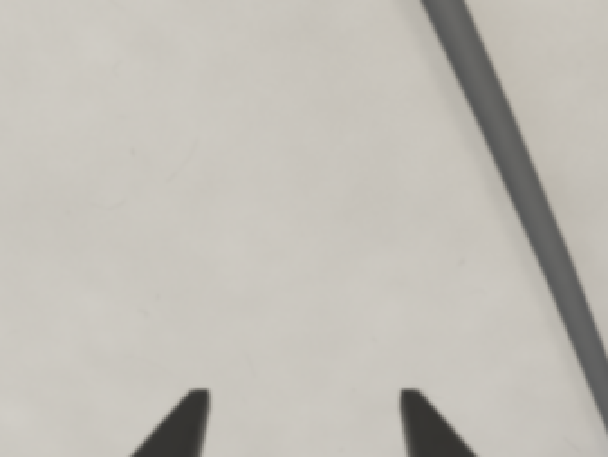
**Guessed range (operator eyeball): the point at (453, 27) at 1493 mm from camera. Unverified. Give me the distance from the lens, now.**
Depth: 92 mm.

